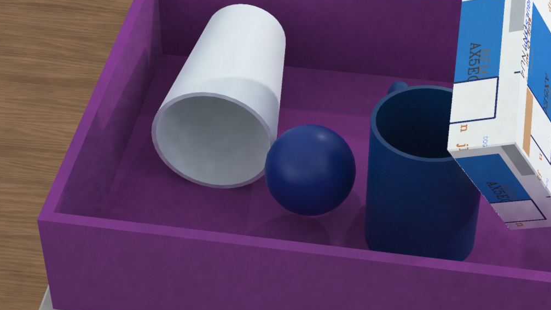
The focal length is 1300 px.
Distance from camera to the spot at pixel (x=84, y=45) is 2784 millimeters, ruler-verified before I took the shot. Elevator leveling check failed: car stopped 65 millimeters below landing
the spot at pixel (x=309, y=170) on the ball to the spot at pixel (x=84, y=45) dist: 1988 millimeters.
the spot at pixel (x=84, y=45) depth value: 2784 millimeters.
